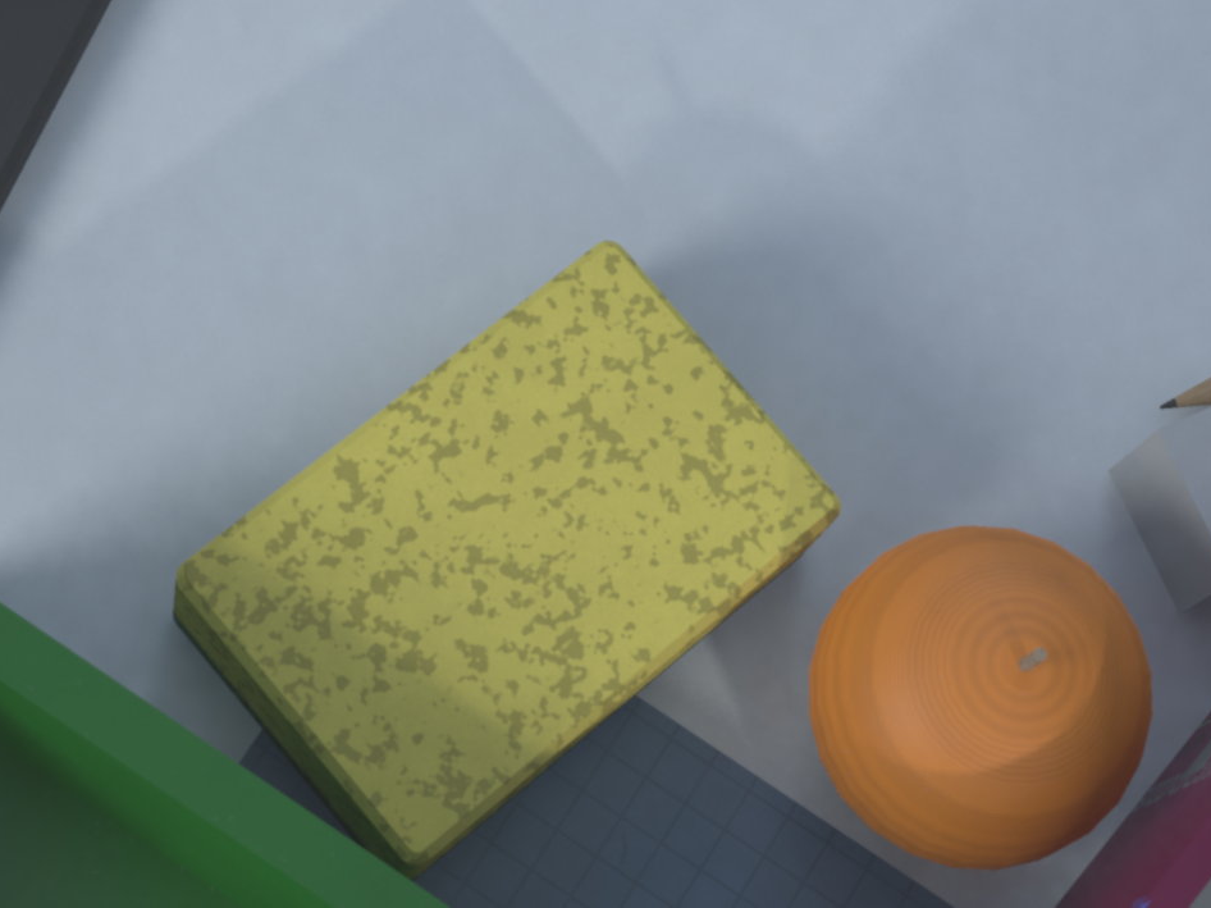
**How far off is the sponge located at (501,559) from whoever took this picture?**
57.7 cm.

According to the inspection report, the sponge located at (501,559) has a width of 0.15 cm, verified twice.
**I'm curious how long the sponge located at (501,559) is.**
11.6 cm.

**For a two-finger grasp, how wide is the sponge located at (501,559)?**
About 7.4 cm, going by the photo. Is 0.15 cm a typo?

